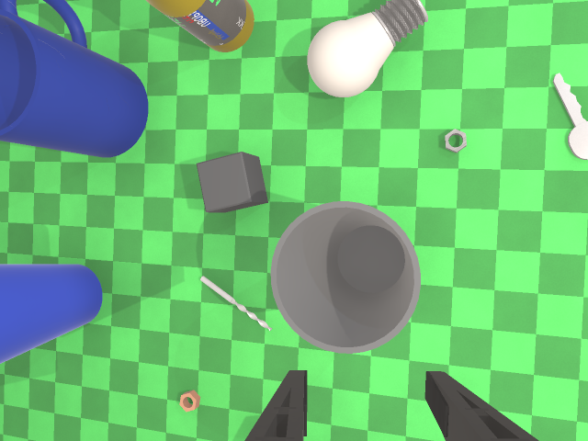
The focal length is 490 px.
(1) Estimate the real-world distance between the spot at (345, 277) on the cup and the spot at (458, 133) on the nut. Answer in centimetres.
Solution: 11.9 centimeters.
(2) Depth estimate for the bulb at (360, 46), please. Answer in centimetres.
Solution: 28.9 centimeters.
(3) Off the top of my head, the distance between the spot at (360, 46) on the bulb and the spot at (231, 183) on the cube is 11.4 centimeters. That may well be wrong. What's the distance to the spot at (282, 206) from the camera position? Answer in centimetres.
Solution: 34.9 centimeters.
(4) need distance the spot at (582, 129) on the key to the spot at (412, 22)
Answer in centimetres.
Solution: 12.1 centimeters.
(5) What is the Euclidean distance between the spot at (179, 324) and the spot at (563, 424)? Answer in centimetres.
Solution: 27 centimeters.
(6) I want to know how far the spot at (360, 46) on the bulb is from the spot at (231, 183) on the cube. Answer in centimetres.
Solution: 11.8 centimeters.
